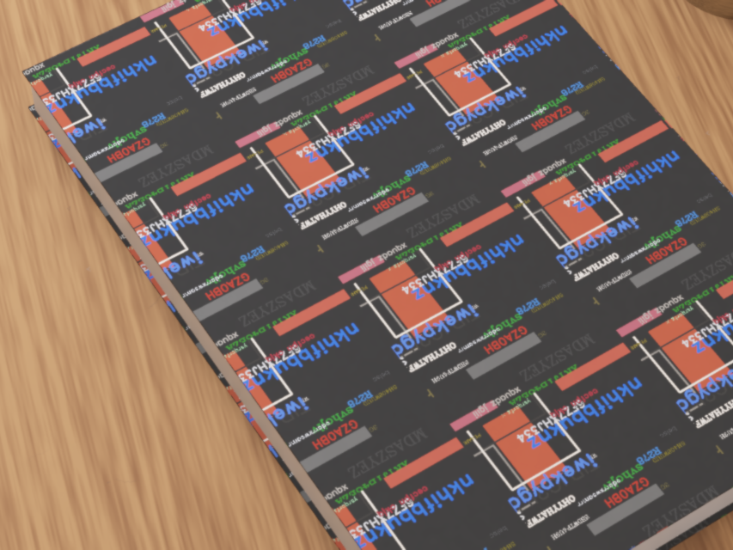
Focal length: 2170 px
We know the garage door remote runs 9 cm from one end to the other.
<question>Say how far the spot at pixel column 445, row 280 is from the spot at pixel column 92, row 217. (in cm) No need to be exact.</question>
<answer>12 cm</answer>
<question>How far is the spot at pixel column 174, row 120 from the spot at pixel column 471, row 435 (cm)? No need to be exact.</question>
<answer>15 cm</answer>
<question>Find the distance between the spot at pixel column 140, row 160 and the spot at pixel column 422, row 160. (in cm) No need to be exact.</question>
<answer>9 cm</answer>
